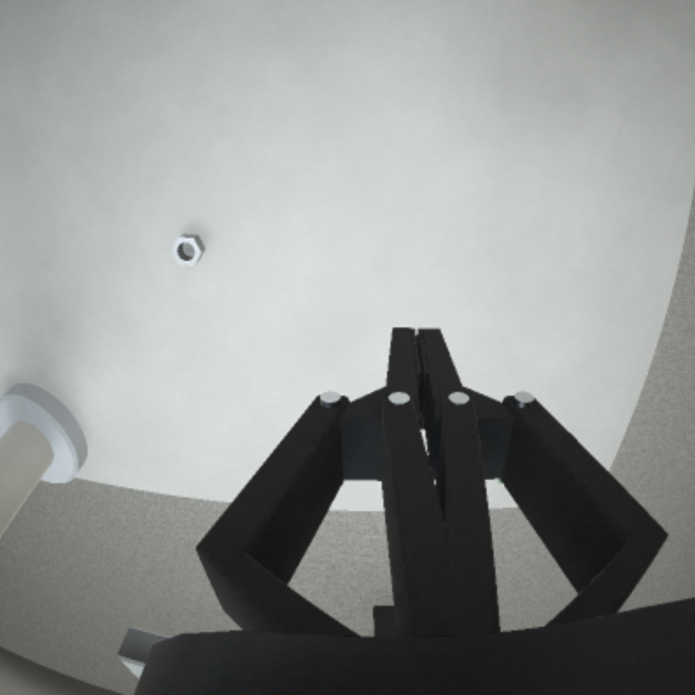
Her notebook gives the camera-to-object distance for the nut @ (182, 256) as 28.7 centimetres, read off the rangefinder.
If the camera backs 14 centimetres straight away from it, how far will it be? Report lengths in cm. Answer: 42.7
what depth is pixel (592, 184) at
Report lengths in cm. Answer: 26
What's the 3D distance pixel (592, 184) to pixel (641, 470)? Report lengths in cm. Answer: 211.6
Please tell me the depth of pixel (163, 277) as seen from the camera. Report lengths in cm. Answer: 30
